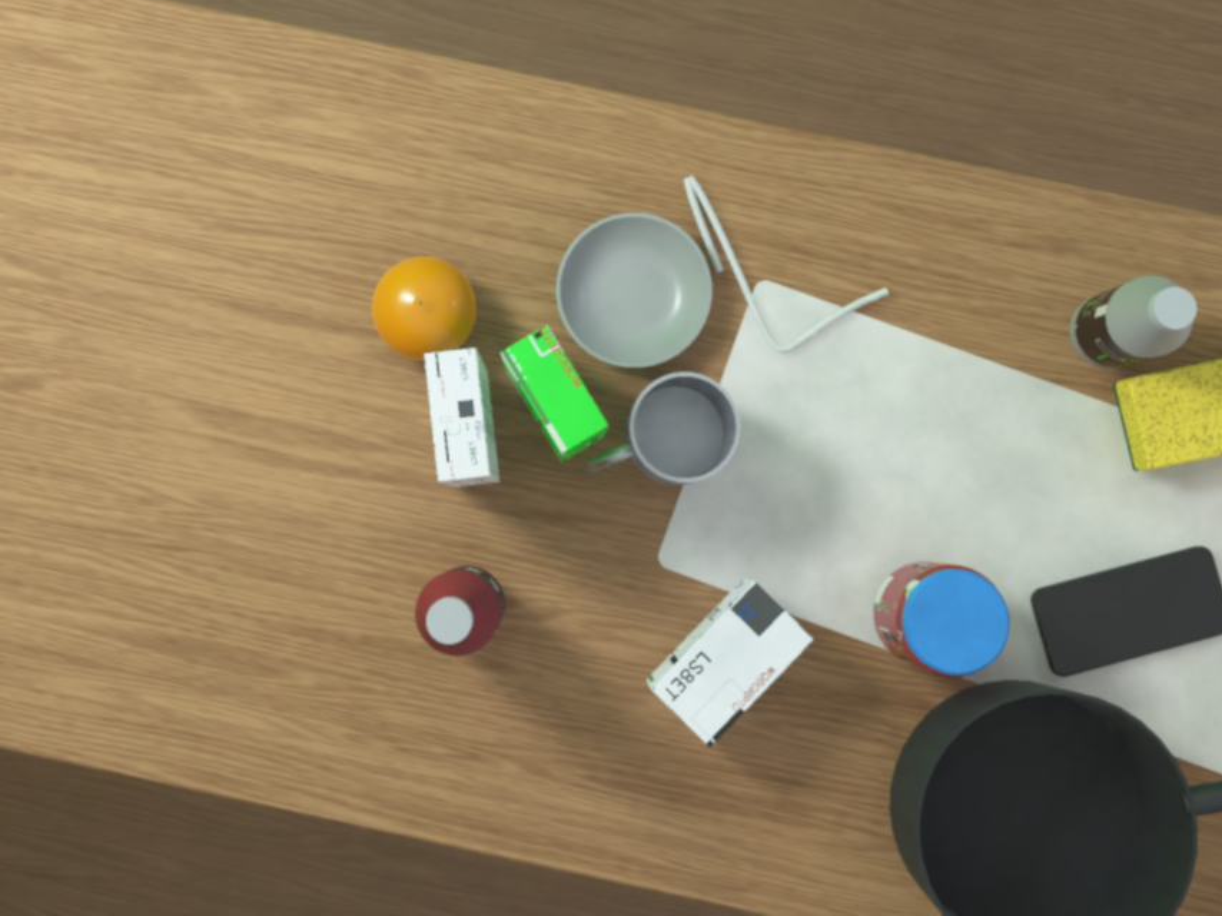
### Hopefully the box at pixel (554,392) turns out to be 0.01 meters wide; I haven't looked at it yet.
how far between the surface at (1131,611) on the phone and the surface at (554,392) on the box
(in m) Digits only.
0.5

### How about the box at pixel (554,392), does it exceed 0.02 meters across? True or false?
true

